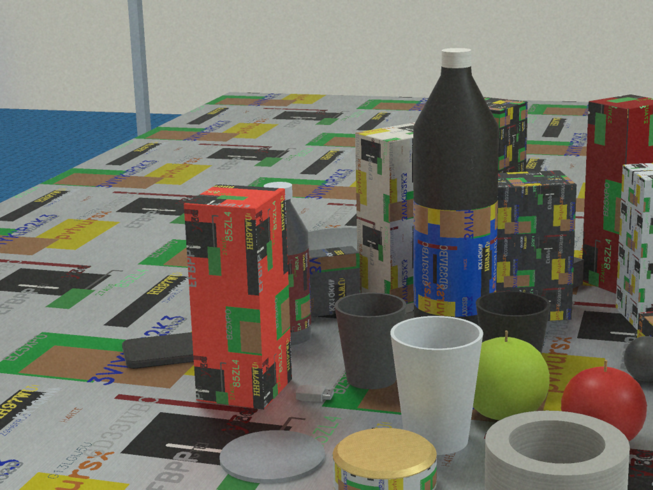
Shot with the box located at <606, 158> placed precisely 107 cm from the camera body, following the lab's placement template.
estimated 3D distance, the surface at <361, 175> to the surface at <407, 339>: 26 cm
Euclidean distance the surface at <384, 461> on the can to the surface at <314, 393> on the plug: 16 cm
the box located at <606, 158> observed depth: 107 cm
